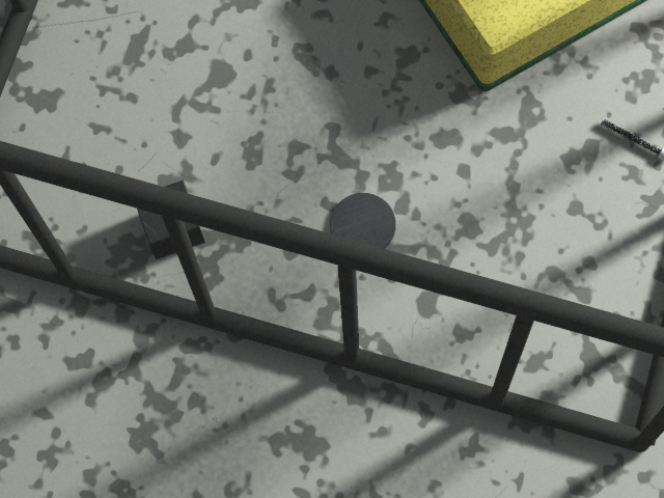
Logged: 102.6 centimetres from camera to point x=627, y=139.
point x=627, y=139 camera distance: 102.6 centimetres
